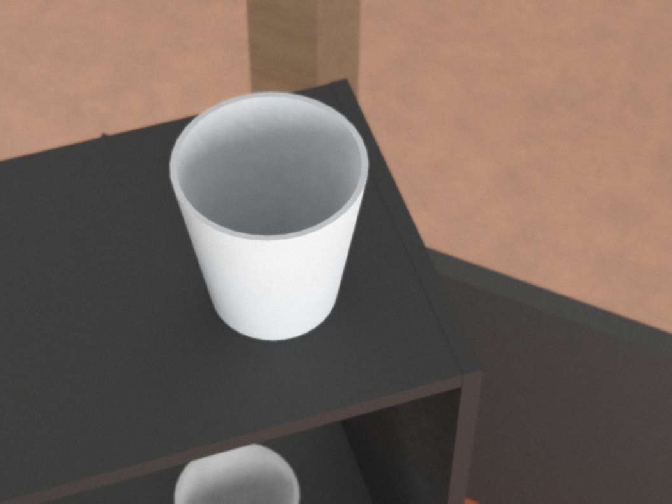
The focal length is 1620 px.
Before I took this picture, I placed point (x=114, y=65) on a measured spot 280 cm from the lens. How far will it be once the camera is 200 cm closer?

80 cm

